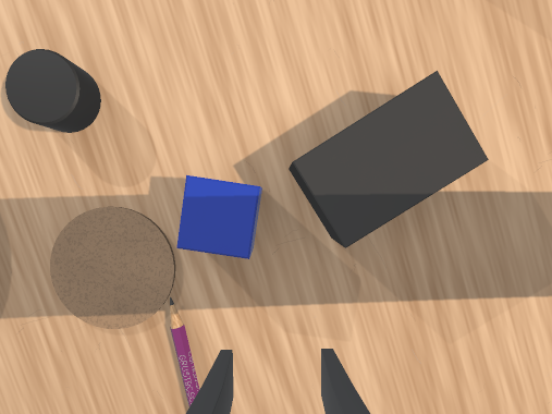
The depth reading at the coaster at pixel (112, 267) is 24 cm.
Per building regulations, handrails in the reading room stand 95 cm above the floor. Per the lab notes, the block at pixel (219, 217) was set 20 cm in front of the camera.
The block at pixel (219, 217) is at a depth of 20 cm.
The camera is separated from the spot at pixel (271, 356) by 25 cm.
